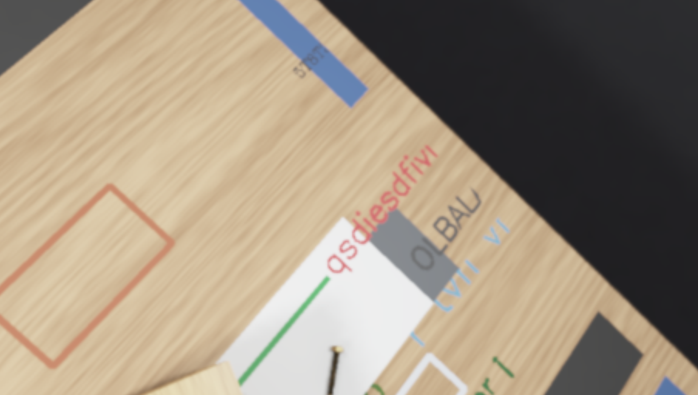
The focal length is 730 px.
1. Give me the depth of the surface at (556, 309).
Approx. 46.3 cm.
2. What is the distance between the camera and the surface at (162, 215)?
Approx. 38.9 cm.
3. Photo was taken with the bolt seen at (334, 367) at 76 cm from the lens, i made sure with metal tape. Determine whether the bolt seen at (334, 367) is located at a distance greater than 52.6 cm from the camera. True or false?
True.
